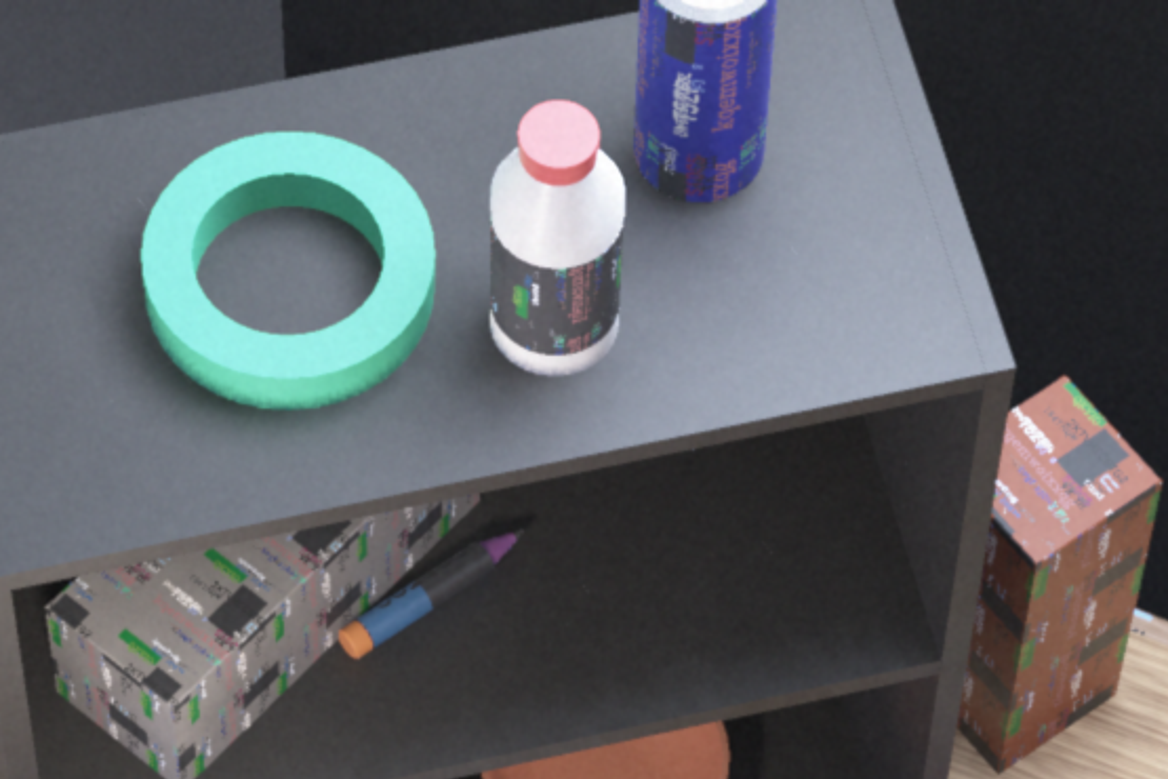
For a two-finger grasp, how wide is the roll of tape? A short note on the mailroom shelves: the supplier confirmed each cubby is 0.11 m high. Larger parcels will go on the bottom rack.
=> My estimate is 0.11 m.
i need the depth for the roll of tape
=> Around 2.16 m.
